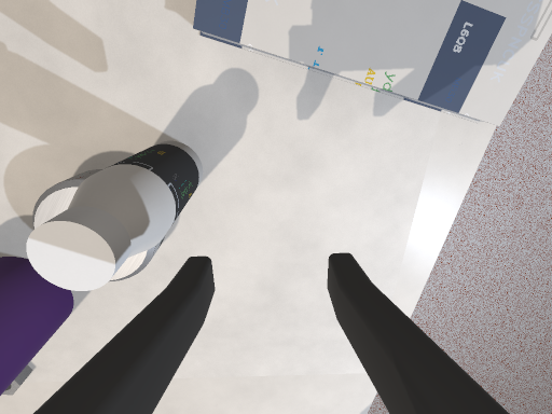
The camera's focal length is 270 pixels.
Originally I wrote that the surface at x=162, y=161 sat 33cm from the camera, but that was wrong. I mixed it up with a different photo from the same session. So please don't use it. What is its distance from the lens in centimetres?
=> 16cm
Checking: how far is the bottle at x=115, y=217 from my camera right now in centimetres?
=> 11cm
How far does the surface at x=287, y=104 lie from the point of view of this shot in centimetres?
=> 20cm
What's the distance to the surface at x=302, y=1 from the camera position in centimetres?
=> 16cm
